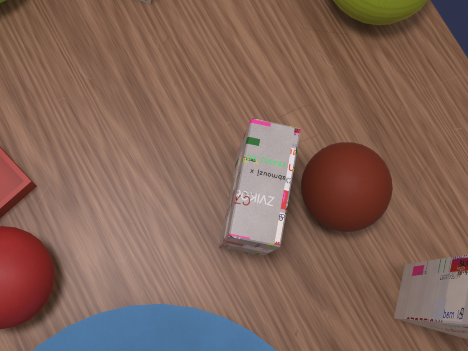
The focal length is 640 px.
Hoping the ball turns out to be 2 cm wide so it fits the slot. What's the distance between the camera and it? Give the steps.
Actual size ≈ 5.5 cm
Edges: (301, 187), (392, 187)
Size in the image = 392 - 301 = 91 px
Distance from the camera = focal length × actual size / size in the image = 640 × 5.5 / 91 = 38.7 cm
